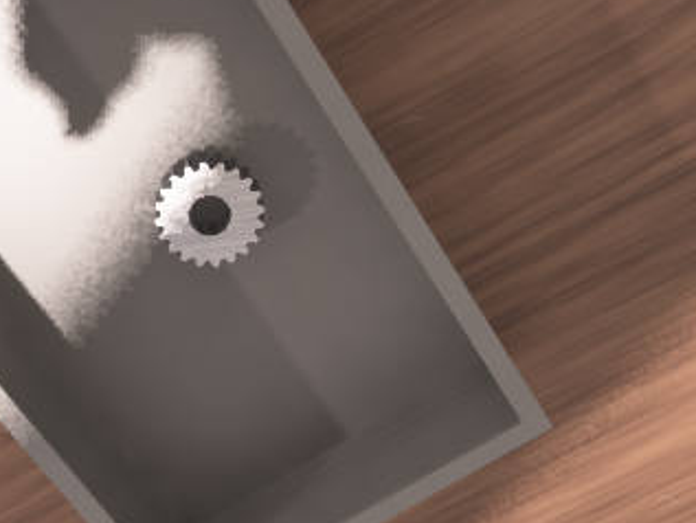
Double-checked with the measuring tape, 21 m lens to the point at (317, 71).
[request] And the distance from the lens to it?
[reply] I think there's been a mix-up: it looks like 0.201 m, not 21 m.
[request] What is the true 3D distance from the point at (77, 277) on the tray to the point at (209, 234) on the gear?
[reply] It comes to 0.033 m.
